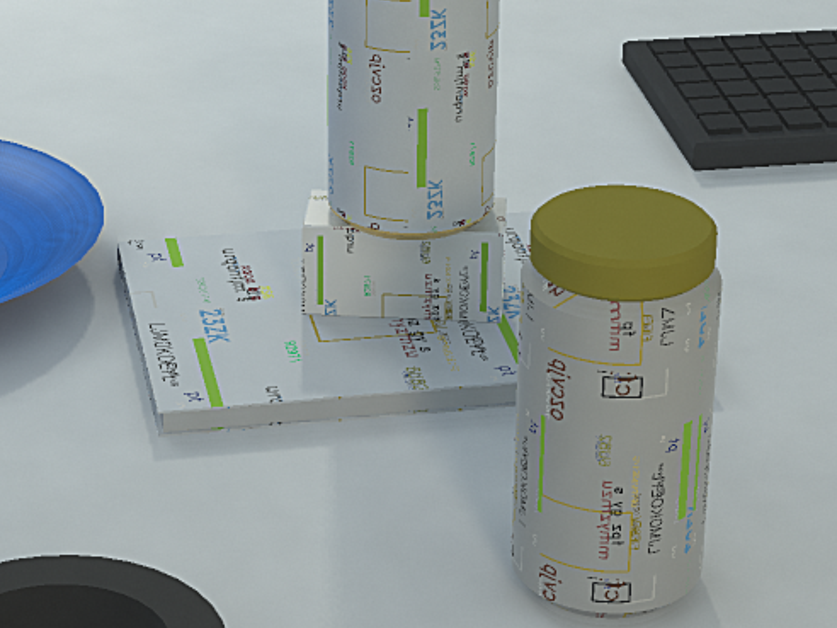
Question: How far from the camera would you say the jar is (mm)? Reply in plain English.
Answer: Seen from the camera, the jar lies at a depth of 887 mm.

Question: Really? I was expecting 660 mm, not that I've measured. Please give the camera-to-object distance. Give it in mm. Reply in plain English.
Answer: The jar has a depth from the camera of 887 mm.

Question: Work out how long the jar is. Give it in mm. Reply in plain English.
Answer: The true length of the jar, not its pixel size, is 144 mm.

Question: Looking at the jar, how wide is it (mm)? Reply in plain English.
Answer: For the jar, the width is 64 mm.

